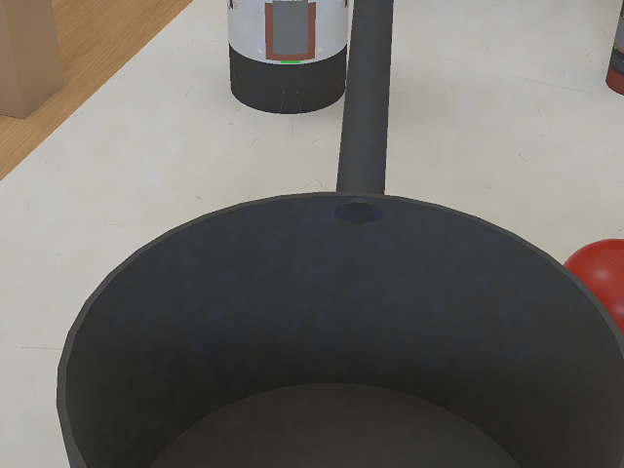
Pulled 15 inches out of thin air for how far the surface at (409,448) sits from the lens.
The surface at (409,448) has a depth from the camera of 18 inches.
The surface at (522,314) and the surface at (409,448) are 4 inches apart.
